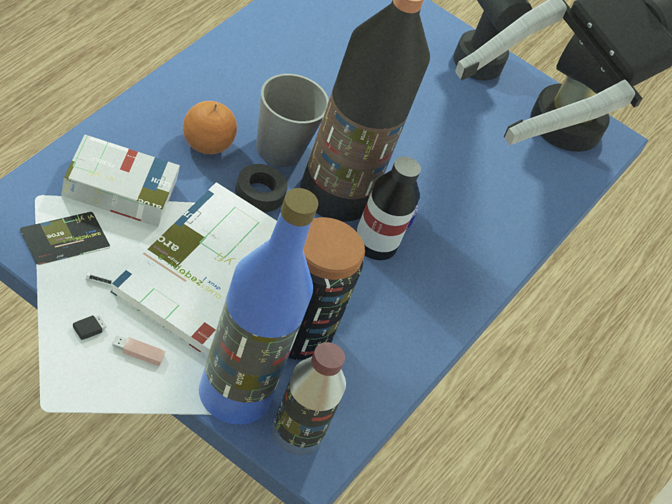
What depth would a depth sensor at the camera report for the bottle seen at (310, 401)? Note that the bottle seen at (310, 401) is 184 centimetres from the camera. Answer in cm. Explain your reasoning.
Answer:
Depth ≈ 184.0 cm (given)
Answer: 184.0 cm
